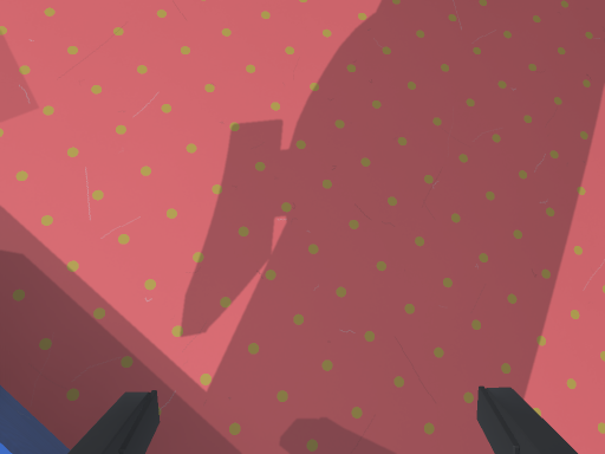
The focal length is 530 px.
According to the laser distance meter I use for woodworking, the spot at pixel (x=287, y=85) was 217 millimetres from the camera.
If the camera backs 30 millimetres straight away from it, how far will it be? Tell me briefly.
Going by the figure you gave, it's 247 millimetres.
